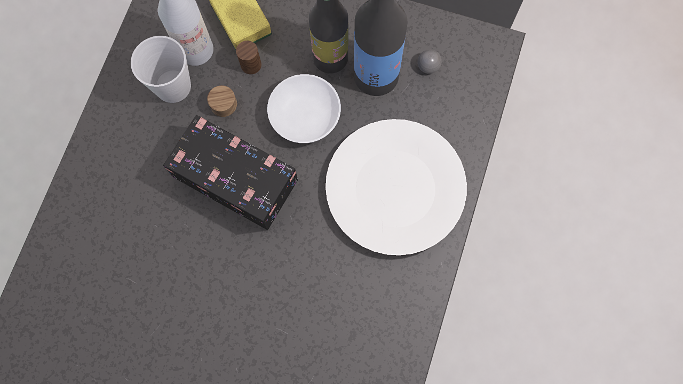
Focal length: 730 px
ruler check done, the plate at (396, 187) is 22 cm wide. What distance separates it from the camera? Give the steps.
Actual span ≈ 22.0 cm, as given
Endpoints: (346, 137), (445, 236)
Span in the image = √((445 − 346)² + (236 − 137)²) = 140 px
Distance = focal length × actual span / span in the image = 730 × 22.0 / 140 = 114.7 cm
